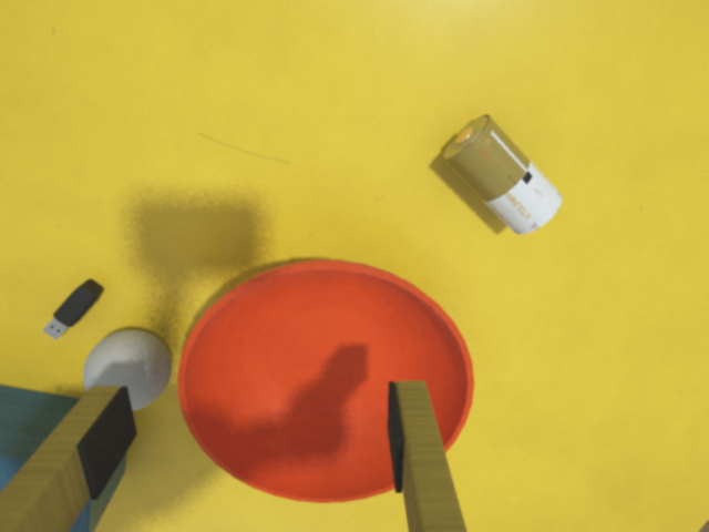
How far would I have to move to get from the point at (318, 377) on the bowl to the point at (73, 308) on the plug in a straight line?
about 12.8 centimetres
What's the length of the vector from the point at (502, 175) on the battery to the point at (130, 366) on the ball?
about 18.7 centimetres
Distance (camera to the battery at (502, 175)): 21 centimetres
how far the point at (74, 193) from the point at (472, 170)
about 19.8 centimetres
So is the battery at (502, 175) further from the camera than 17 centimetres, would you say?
yes
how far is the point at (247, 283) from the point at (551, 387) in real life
about 20.6 centimetres
